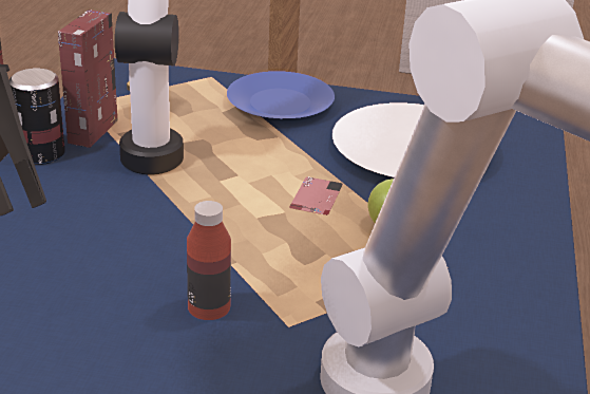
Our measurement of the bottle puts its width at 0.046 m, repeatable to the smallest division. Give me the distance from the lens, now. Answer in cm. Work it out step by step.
Real size = 4.6 cm (as stated)
Opposite edges: (187, 260), (230, 260)
Size in the image = 230 - 187 = 43 px
Focal length: about 960 px
Distance from the camera = focal length * real size / size in the image = 960 * 4.6 / 43 = 102.7 cm
